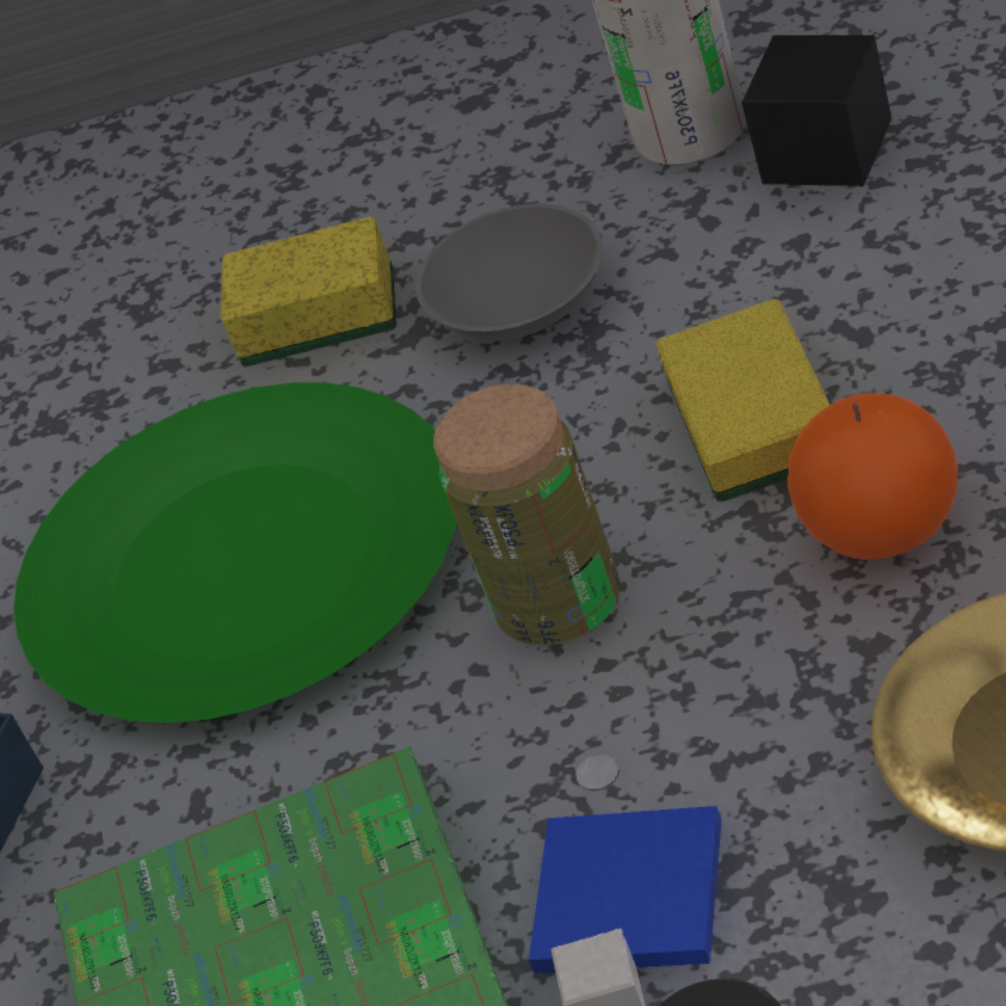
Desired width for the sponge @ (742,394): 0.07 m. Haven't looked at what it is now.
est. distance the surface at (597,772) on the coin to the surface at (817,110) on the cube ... 0.416 m
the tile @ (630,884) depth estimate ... 1.173 m
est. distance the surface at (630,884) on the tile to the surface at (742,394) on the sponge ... 0.285 m
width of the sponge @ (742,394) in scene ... 0.067 m
